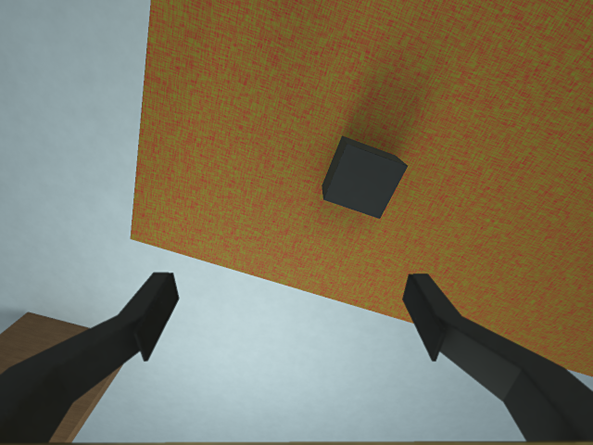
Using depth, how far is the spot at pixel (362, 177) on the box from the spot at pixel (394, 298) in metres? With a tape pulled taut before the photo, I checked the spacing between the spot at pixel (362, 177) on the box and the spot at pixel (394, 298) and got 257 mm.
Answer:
0.257 meters.
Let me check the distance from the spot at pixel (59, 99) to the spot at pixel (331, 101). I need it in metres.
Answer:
1.188 meters.
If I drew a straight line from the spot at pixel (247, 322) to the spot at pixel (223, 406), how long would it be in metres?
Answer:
0.772 meters.
